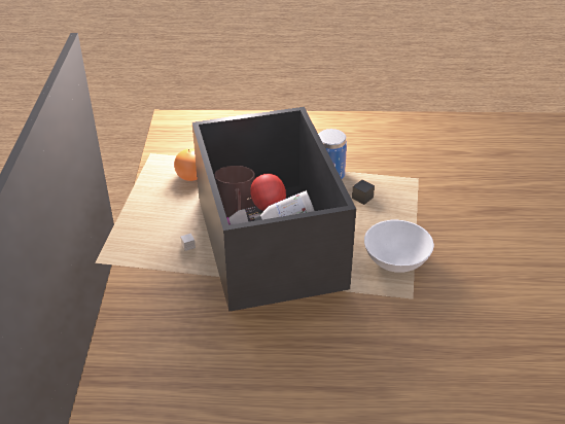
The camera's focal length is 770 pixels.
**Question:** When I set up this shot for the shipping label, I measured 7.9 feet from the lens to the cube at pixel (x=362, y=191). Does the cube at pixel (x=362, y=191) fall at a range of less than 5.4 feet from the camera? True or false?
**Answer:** false

